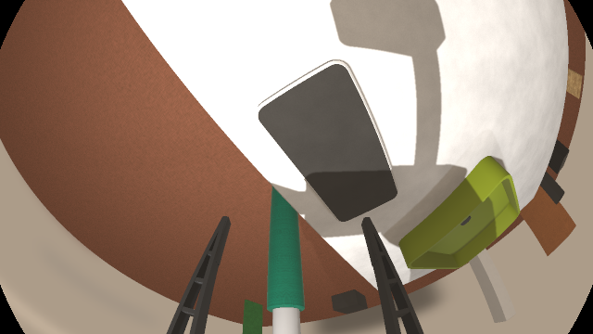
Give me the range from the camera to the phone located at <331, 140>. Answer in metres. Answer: 0.139 meters
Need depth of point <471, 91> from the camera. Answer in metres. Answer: 0.121 meters
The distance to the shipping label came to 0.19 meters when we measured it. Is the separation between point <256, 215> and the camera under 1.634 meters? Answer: yes
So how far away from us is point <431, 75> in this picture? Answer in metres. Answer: 0.116 meters
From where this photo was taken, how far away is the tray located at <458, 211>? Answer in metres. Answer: 0.18 meters
